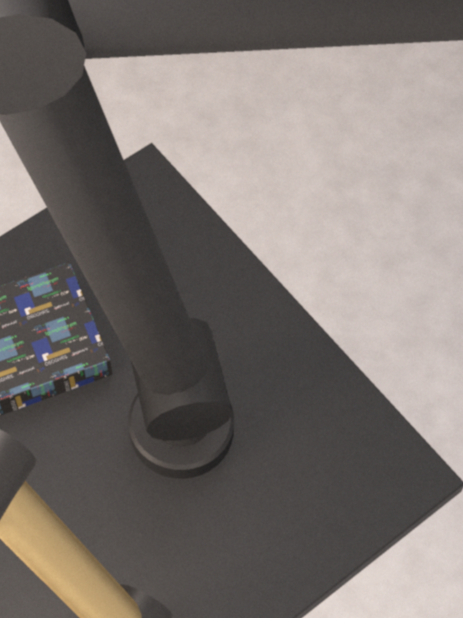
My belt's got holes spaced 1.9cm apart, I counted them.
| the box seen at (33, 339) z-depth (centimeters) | 139.2 |
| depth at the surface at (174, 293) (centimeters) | 108.4 |
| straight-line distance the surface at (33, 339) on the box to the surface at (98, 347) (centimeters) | 7.4 |
